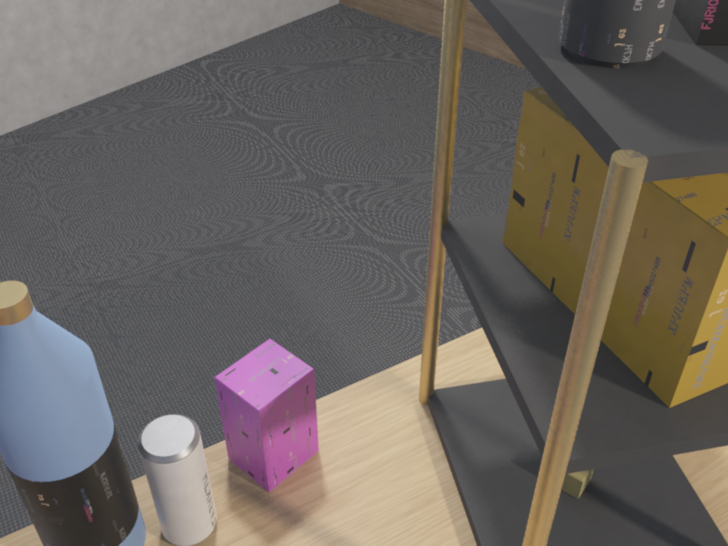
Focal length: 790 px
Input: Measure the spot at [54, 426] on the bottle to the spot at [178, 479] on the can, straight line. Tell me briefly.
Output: Around 13.3 cm, point to point.
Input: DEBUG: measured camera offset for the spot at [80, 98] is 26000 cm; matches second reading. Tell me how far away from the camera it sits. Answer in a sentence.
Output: Roughly 330.5 cm. The 26000 cm figure must have the wrong number or unit.
